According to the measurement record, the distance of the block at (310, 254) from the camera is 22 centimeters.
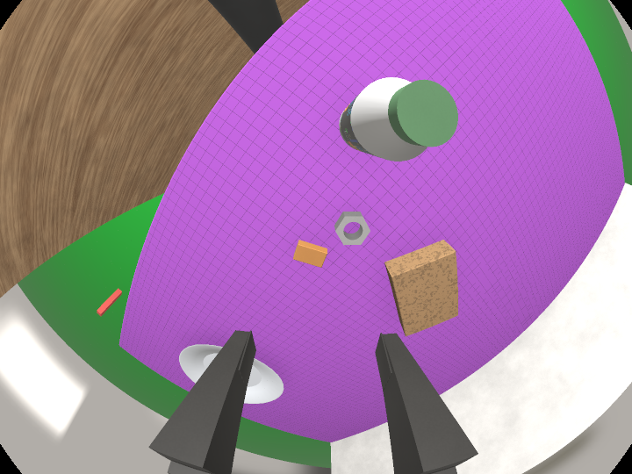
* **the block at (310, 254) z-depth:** 22 centimeters.
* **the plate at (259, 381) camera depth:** 32.6 centimeters.
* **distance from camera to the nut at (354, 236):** 21.6 centimeters.
